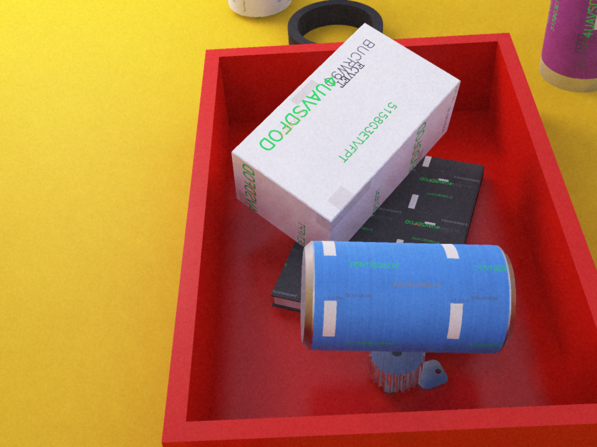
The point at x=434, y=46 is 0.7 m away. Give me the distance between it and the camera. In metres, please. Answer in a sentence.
The point at x=434, y=46 has a depth from the camera of 0.7 m.
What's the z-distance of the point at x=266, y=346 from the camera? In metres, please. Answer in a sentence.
The camera depth at the point at x=266, y=346 is 0.573 m.
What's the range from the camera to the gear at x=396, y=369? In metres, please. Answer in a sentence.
The gear at x=396, y=369 has a depth from the camera of 0.526 m.
